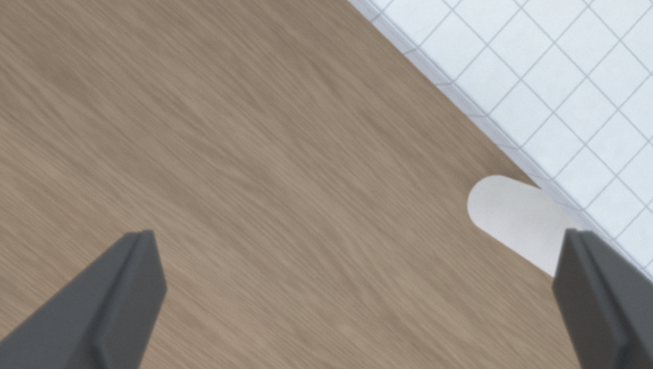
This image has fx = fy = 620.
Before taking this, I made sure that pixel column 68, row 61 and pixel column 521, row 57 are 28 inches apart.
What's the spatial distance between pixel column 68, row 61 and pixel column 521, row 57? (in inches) 28 inches
